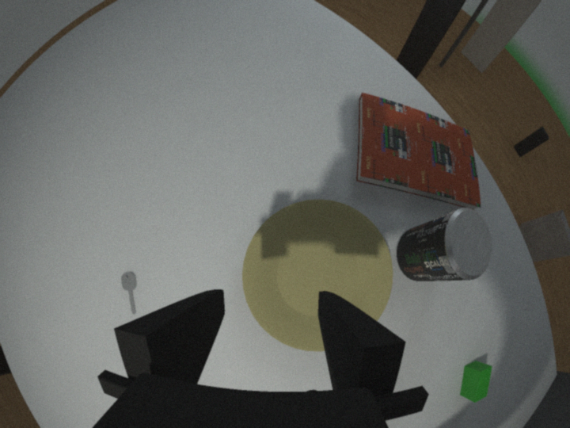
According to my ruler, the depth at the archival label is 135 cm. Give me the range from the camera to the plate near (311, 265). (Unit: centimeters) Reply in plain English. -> In camera coordinates, the plate near (311, 265) has a depth of 28 cm.
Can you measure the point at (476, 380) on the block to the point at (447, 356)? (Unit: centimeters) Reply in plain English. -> From the point at (476, 380) on the block to the point at (447, 356) it is 7 cm.
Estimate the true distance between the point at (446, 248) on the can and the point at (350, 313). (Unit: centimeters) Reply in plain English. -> The point at (446, 248) on the can and the point at (350, 313) are 16 cm apart.
